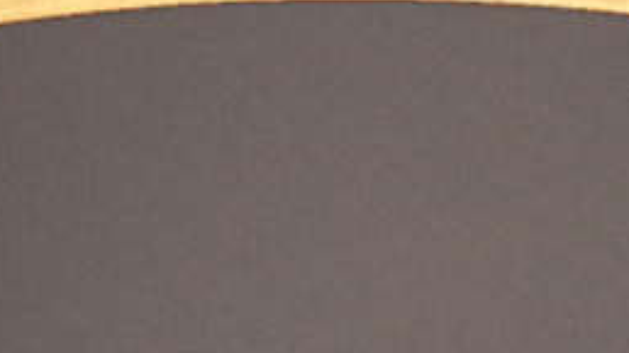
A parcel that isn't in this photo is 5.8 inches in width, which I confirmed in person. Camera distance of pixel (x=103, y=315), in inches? 11.2 inches.
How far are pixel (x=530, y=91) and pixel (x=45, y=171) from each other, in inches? 9.8 inches.
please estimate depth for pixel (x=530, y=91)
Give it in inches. 11.8 inches.
